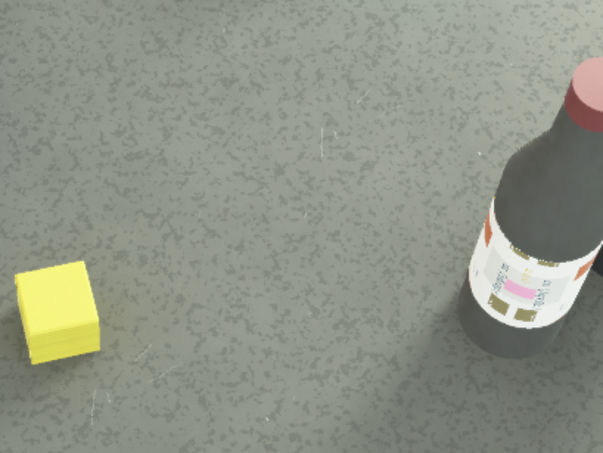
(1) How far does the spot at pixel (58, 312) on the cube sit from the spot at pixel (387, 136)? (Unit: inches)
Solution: about 9 inches
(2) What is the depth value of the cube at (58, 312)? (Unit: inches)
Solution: about 37 inches
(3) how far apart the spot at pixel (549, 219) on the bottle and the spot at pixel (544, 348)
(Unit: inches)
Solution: about 6 inches
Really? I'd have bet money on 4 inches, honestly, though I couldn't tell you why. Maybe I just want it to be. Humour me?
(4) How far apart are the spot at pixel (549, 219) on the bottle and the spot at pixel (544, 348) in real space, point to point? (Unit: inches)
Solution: about 6 inches
